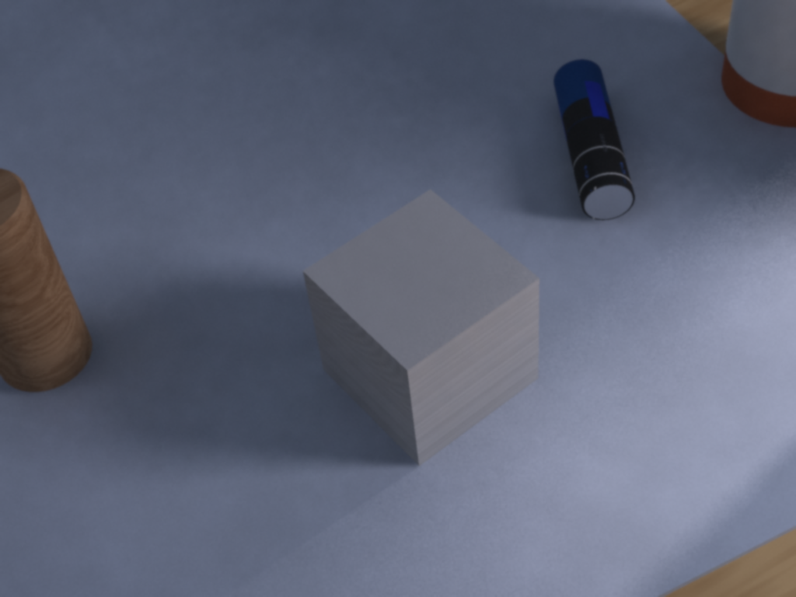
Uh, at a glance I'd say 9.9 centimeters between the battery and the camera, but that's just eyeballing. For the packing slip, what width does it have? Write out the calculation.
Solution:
Distance ~ 44.0 cm
Endpoints: (567, 145), (617, 133)
Span in pixels = sqrt((617 - 567)**2 + (145 - 133)**2) = 51 px
Focal length ~ 1260 px
Real span = distance * span in pixels / focal length = 44.0 * 51 / 1260 = 1.8 cm
